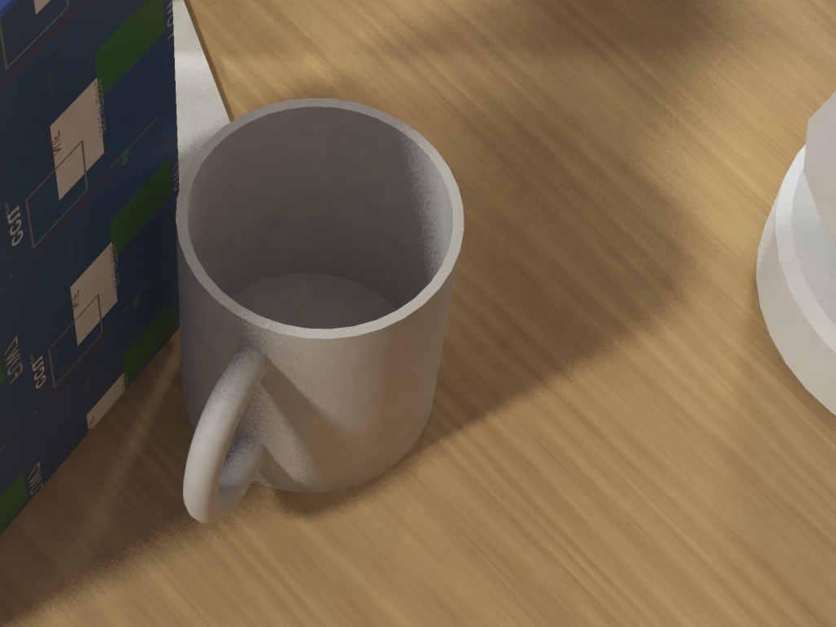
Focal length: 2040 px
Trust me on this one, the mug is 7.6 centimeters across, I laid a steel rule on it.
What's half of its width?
3.8 centimeters
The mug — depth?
64.7 centimeters
